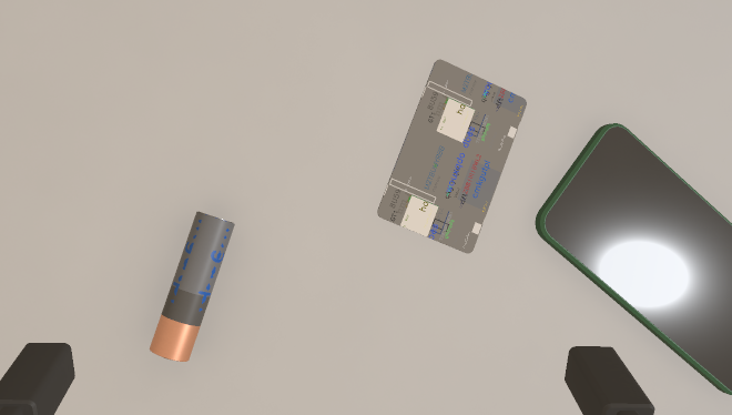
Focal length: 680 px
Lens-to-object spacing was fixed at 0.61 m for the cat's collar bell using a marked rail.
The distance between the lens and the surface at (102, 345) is 0.303 m.
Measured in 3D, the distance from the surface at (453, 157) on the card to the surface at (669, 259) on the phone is 0.129 m.
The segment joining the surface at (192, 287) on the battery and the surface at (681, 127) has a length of 0.274 m.
